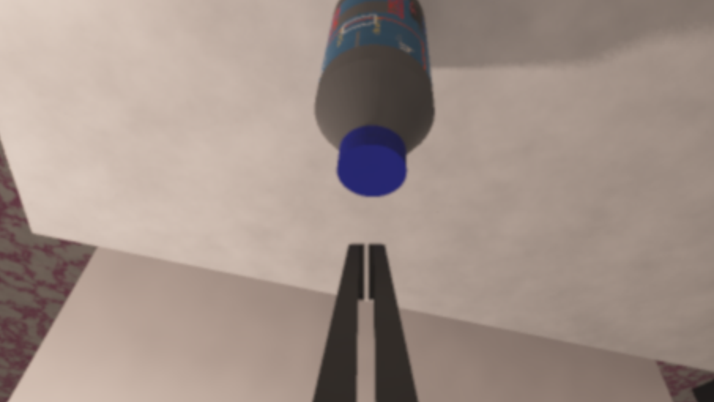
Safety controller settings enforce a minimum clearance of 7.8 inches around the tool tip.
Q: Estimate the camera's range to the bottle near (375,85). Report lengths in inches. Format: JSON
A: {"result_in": 7.7}
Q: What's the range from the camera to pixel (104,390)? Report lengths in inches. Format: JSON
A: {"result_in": 22}
